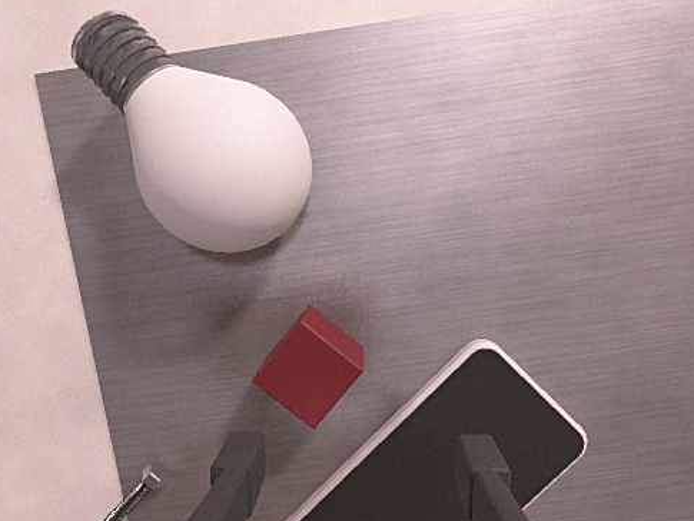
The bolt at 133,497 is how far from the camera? About 8 inches
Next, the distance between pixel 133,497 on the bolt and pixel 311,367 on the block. About 4.2 inches
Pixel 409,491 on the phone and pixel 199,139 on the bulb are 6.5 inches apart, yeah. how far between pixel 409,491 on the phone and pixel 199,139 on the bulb 6.5 inches
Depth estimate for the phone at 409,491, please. About 7.9 inches
